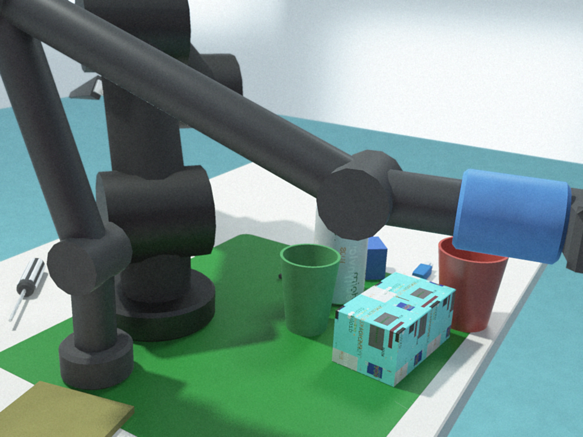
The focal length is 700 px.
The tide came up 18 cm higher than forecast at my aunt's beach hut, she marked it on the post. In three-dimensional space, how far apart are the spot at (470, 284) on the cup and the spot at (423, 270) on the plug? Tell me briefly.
They're about 15.6 cm apart.
